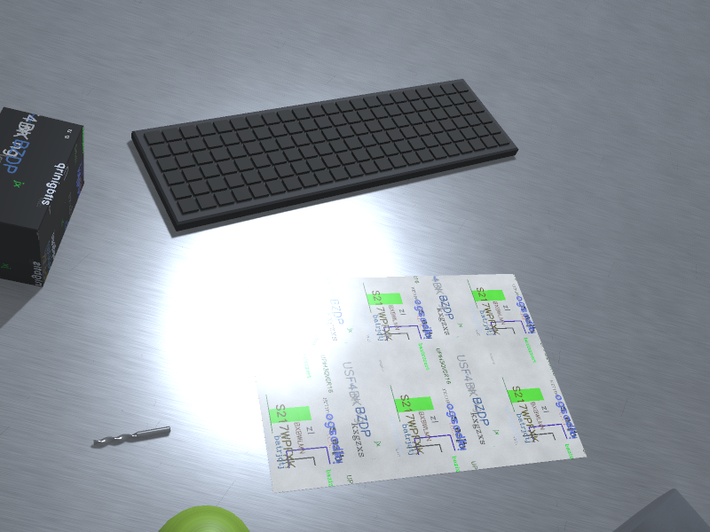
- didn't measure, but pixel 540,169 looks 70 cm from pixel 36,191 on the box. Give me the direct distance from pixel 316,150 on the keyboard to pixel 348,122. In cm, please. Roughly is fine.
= 6
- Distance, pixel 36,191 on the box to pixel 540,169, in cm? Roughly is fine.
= 58
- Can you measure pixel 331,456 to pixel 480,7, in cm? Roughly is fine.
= 76
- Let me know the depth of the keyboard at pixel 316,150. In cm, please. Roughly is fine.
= 87
